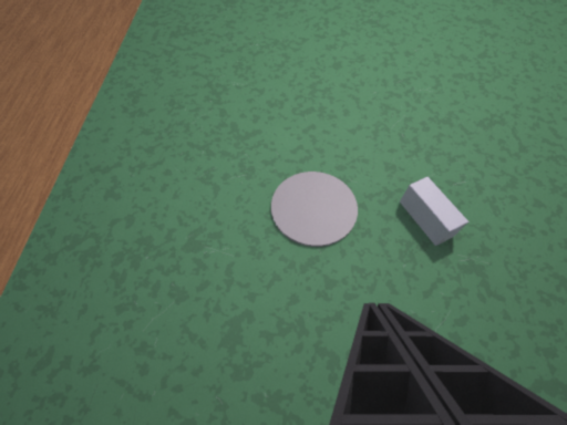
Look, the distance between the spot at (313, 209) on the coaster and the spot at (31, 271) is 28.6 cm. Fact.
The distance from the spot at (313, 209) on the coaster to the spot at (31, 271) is 28.6 cm.
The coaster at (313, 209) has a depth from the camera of 35 cm.
